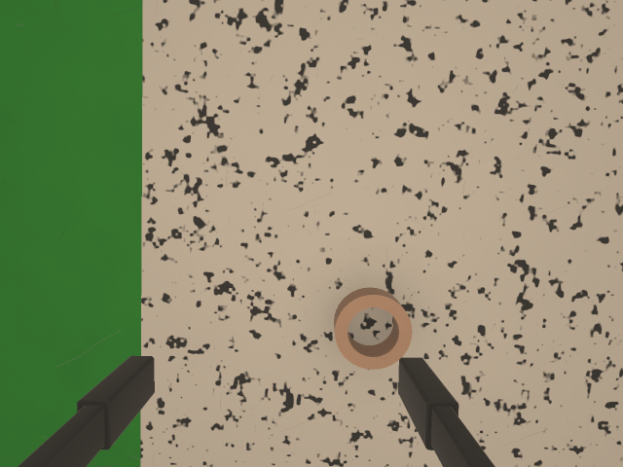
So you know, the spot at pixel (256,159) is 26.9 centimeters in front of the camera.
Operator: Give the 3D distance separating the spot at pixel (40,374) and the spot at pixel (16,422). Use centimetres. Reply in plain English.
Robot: Straight line: 4.4 centimetres.
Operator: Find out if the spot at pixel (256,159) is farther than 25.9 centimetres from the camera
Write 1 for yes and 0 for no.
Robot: 1
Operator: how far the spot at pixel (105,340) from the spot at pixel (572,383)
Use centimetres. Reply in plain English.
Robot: I get 34.1 centimetres.
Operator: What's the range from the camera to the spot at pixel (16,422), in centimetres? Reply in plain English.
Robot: 29.3 centimetres from the camera.
